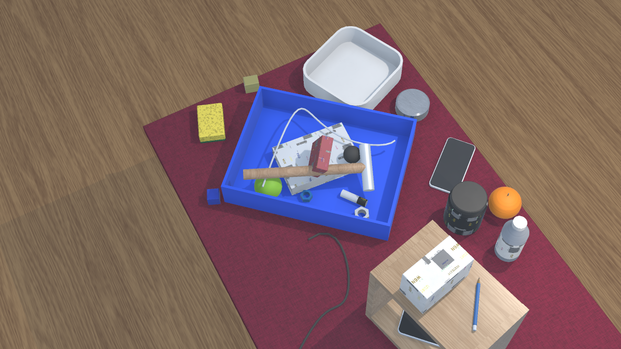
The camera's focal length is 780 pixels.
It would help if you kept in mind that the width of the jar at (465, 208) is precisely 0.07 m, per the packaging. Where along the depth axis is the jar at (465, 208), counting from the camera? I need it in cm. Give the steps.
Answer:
Real span = 7.0 cm (as stated)
Opposite edges: (447, 202), (484, 213)
Span in pixels = sqrt((484 - 447)^2 + (213 - 202)^2) = 39 px
Distance from the camera = focal length * real span / span in pixels = 780 * 7.0 / 39 = 140.0 cm
